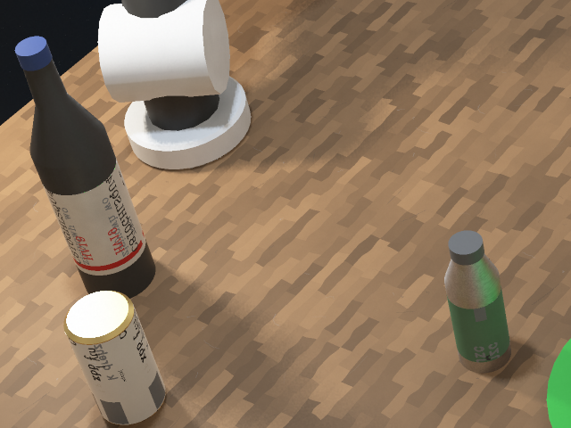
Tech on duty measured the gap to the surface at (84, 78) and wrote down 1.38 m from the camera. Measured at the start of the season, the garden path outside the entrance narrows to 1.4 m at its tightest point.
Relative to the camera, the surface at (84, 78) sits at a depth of 1.38 m.
